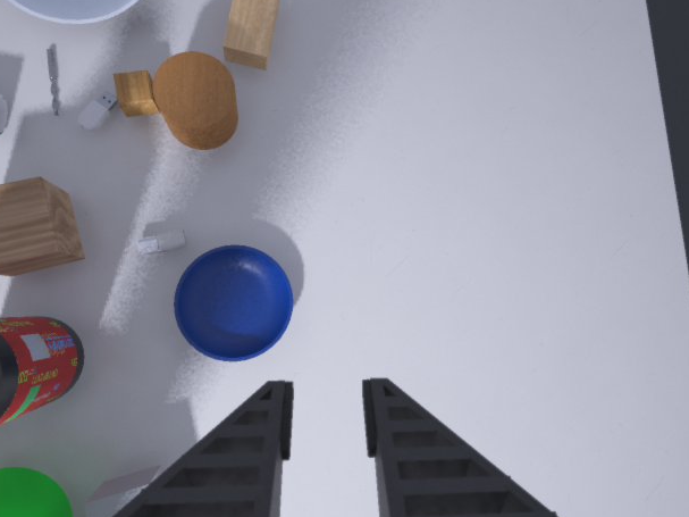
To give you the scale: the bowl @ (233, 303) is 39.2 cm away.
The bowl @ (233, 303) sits 39.2 cm from the camera.
